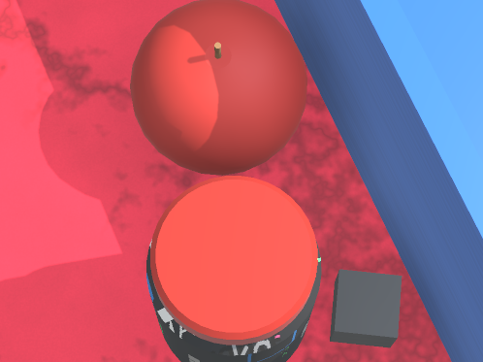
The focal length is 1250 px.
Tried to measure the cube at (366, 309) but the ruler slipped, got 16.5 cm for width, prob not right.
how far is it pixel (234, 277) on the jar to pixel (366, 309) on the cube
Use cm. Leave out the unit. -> 8.8
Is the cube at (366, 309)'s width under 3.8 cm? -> Yes.
